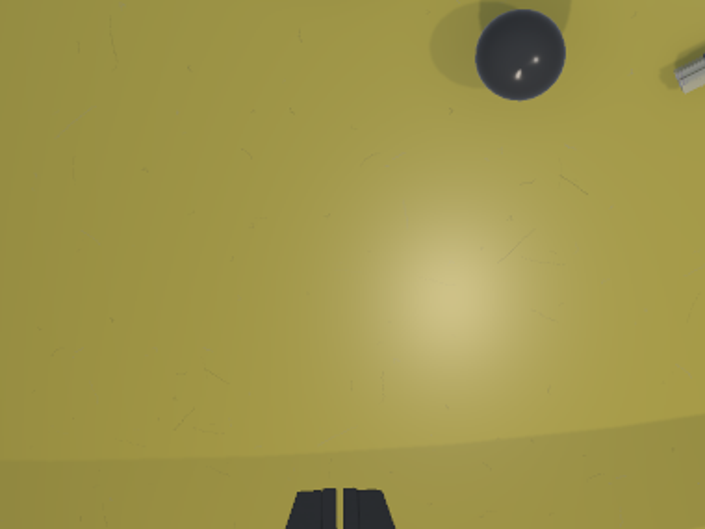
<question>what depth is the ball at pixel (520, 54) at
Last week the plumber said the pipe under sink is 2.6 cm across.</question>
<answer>Approx. 36.4 cm.</answer>
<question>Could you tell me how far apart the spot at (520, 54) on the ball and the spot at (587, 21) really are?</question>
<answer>Approx. 5.5 cm.</answer>
